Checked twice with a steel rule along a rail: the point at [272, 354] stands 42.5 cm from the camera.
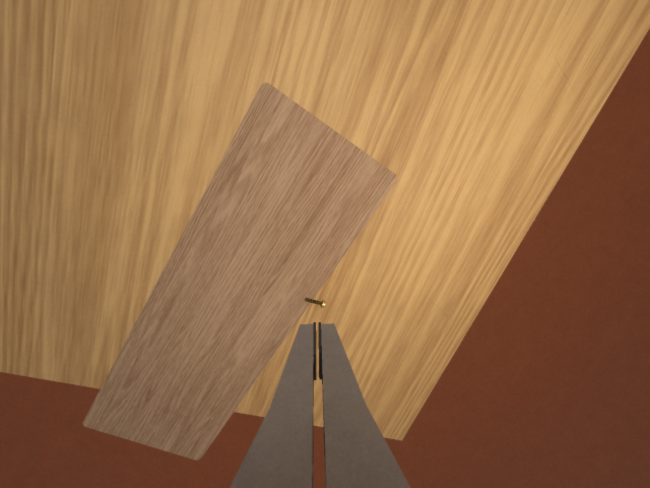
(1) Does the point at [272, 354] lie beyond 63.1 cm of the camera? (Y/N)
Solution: N
